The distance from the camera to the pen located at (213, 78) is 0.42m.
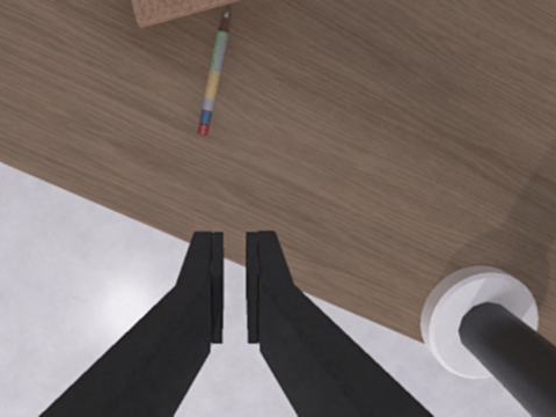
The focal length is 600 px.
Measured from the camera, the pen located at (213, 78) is 0.42m away.
